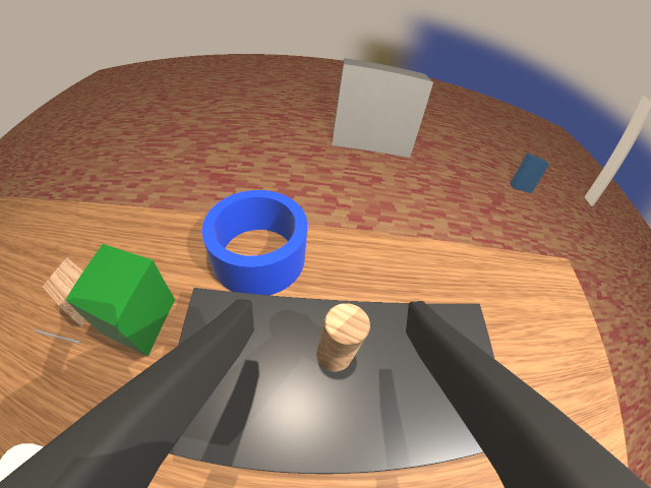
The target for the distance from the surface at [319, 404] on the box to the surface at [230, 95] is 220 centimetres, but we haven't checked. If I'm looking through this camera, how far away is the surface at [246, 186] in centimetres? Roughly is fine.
145 centimetres
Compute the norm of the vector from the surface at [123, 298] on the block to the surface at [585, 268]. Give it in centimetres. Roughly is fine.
224 centimetres
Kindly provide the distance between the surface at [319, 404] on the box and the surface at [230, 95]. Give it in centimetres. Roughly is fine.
279 centimetres
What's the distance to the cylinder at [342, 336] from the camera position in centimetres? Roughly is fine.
14 centimetres
